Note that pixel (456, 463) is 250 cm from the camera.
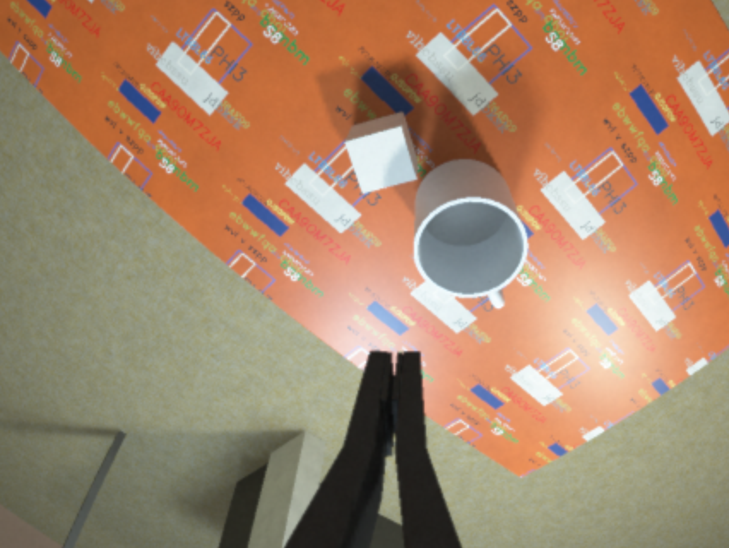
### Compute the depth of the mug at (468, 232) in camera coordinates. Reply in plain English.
55.1 cm.

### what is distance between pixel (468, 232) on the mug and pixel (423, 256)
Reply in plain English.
8.4 cm

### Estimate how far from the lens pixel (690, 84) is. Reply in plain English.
That's 43.1 cm.

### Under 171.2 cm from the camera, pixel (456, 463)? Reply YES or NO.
NO

